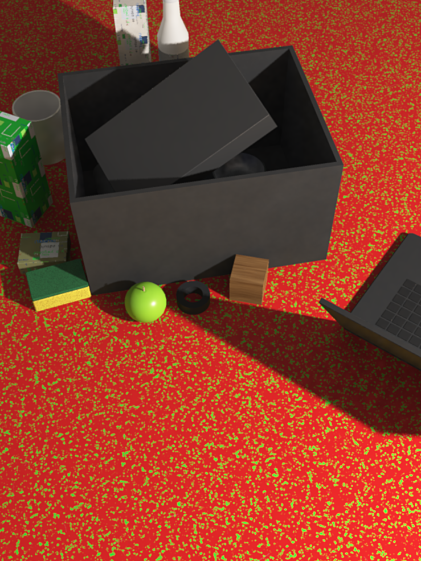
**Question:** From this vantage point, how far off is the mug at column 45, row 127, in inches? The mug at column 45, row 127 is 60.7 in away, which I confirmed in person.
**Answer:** 60.7 in.

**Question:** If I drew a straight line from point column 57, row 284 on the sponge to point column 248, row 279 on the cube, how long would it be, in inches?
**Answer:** 14.1 in.

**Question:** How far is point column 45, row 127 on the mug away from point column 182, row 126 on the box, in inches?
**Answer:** 15.7 in.

